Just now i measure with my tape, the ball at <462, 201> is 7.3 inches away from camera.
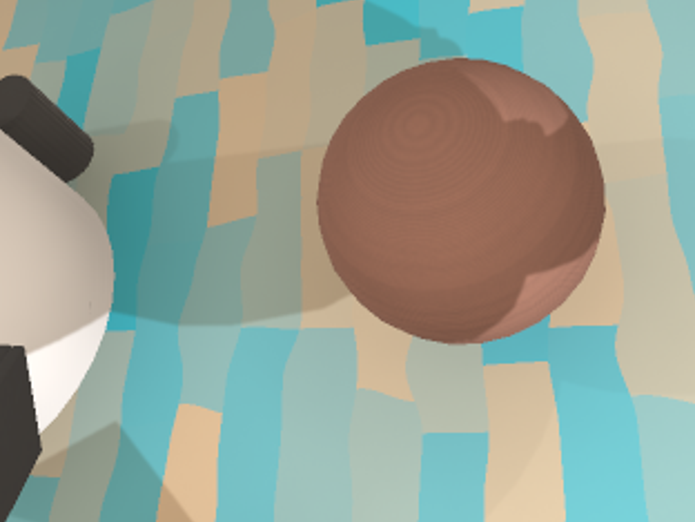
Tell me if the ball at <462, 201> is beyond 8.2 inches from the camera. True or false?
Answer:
False
